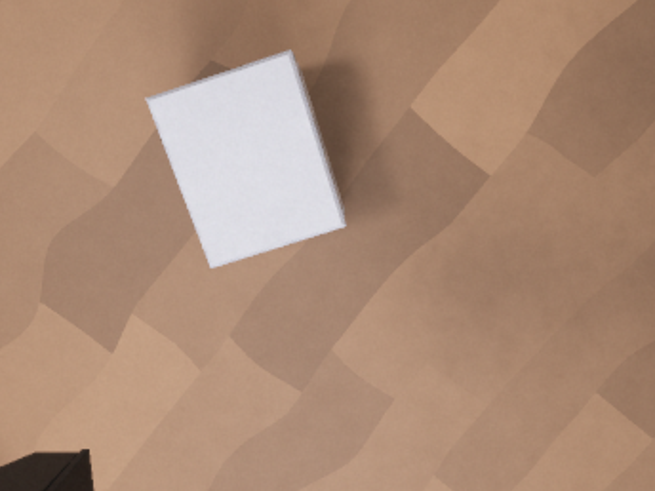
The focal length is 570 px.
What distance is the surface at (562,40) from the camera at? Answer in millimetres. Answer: 221 mm
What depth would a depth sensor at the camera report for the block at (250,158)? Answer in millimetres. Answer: 181 mm
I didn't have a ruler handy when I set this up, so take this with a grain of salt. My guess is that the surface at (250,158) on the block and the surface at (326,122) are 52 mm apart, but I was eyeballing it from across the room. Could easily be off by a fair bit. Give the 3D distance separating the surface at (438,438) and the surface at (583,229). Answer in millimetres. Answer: 110 mm
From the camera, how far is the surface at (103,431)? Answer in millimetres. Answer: 254 mm
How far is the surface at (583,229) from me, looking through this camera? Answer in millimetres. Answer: 234 mm
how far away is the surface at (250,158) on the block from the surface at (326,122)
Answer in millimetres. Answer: 57 mm
